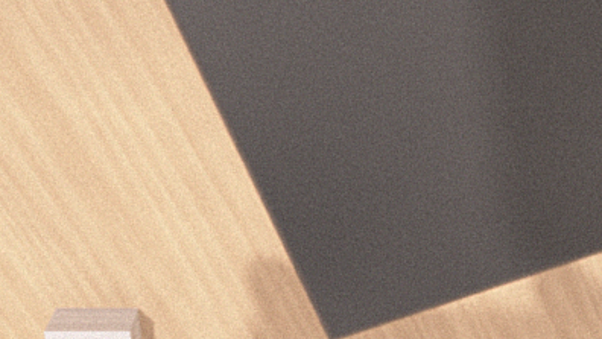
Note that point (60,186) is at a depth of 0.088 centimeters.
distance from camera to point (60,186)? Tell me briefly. It looks closer to 19.2 centimeters, so I'd double-check that 0.088 centimeters.
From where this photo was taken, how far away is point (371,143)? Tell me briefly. 9.3 centimeters, roughly.
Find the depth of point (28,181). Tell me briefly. It's 19.2 centimeters away.
